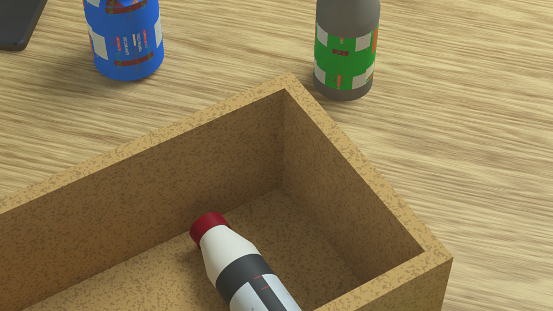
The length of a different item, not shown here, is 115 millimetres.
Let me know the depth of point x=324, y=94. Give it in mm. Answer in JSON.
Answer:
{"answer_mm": 924}
